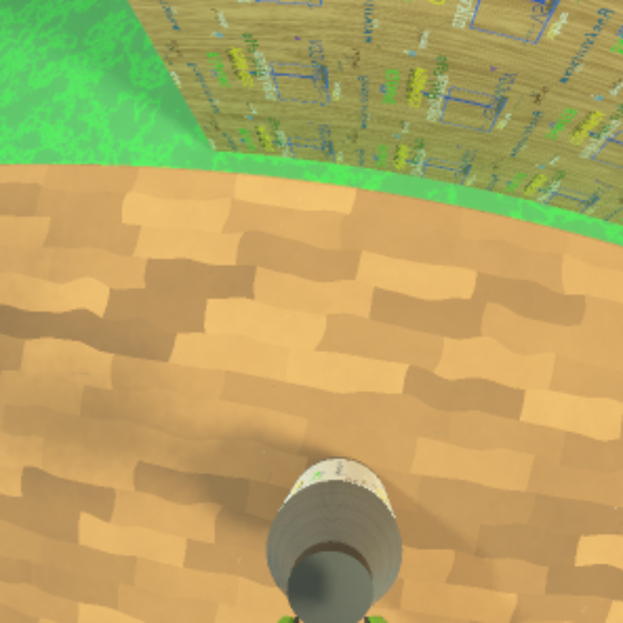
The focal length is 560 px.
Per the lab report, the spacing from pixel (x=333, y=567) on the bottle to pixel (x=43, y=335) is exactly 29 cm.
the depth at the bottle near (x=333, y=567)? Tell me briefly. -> The distance from the camera to the bottle near (x=333, y=567) is 17.9 cm.
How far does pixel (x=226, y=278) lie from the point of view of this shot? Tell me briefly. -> The camera is separated from pixel (x=226, y=278) by 37 cm.
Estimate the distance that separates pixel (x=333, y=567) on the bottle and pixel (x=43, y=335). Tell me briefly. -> Straight-line distance, pixel (x=333, y=567) on the bottle to pixel (x=43, y=335): 29 cm.
